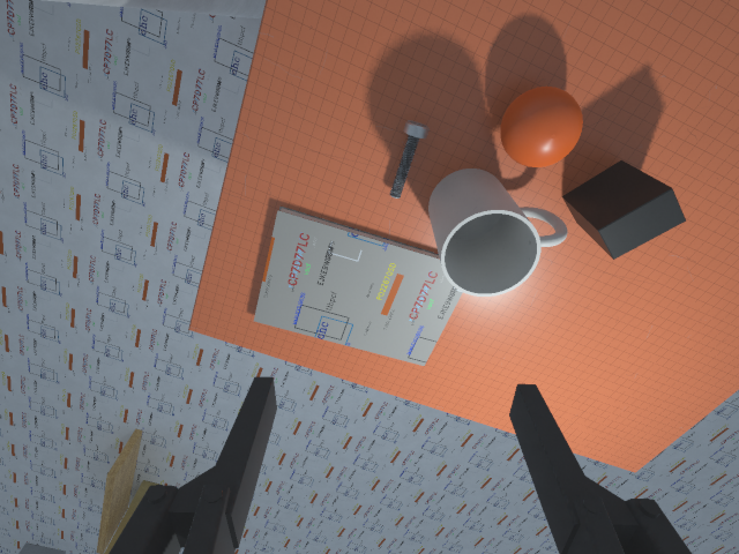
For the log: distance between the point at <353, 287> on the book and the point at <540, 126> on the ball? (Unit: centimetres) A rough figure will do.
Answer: 25 cm
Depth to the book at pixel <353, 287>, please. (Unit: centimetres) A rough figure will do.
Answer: 48 cm
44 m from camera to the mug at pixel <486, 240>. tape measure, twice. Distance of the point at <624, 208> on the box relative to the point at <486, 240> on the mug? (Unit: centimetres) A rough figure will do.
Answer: 13 cm
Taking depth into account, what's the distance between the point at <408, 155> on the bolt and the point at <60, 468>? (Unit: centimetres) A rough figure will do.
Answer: 259 cm
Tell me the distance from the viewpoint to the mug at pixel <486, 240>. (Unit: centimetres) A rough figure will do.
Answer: Roughly 44 cm. The 44 m figure must have the wrong number or unit.
